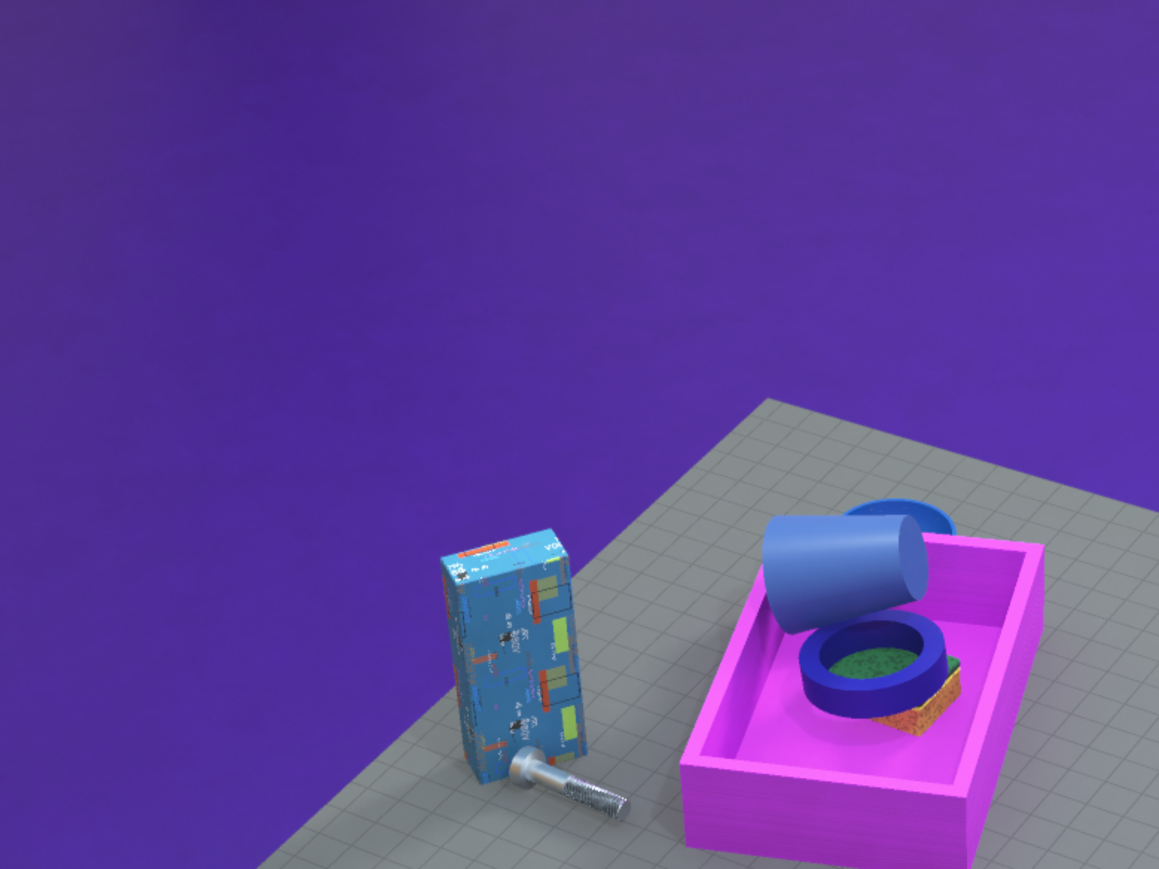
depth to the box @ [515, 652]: 8.1 feet
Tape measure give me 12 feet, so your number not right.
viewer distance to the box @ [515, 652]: 12 feet
